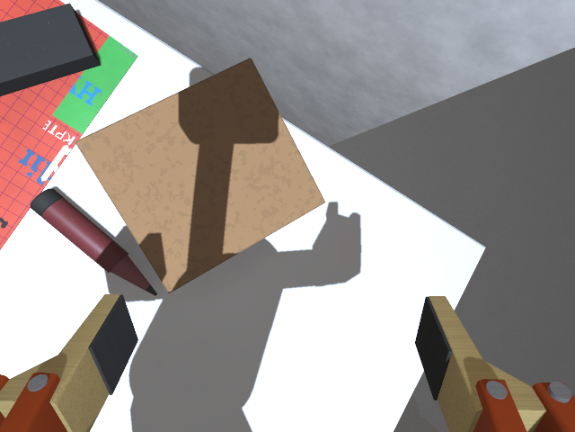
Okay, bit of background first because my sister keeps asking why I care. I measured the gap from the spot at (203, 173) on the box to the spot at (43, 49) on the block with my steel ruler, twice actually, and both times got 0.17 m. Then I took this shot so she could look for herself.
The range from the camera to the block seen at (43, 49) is 0.29 m.
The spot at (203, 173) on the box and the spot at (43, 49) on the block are 0.17 m apart.
